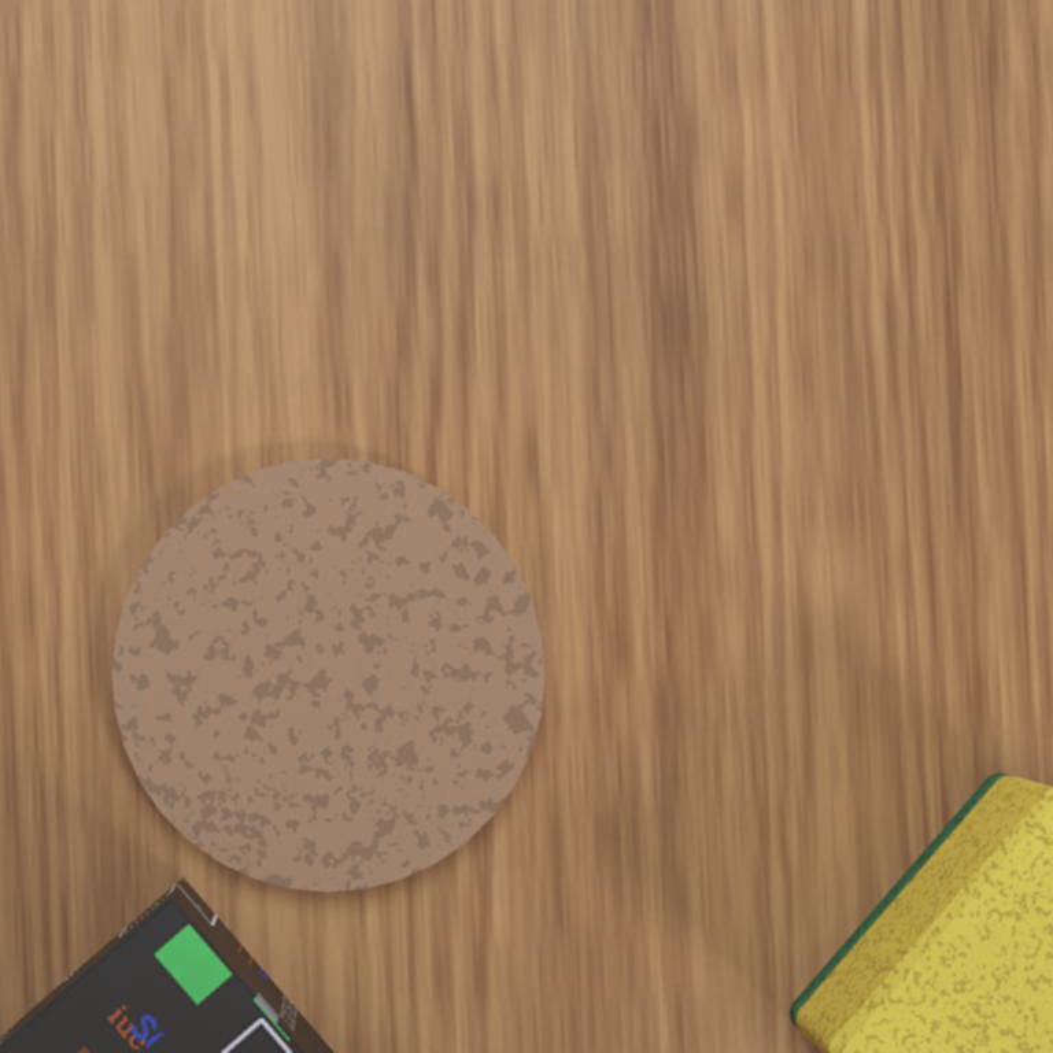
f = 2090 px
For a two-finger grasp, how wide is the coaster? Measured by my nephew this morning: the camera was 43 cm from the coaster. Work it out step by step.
Distance ≈ 43.0 cm (your figure)
Opposite edges: (176, 827), (480, 523)
Span in pixels = √((480 - 176)² + (827 - 523)²) = 430 px
True span = distance · span in pixels / focal length = 43.0 · 430 / 2090 = 8.8 cm
